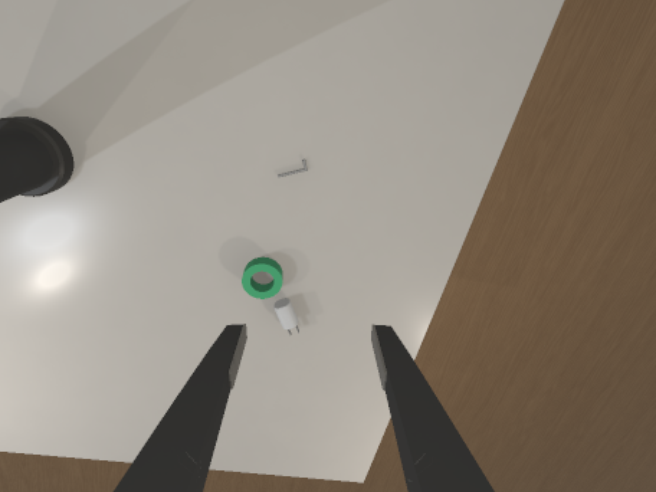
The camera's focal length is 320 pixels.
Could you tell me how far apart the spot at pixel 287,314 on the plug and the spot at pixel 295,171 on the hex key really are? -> 7.9 inches
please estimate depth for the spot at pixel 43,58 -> 12.1 inches
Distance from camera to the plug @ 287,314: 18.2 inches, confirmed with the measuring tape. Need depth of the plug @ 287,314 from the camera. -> 18.2 inches
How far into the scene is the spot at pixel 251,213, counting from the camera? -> 16.2 inches
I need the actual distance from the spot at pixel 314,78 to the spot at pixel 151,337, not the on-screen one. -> 16.9 inches
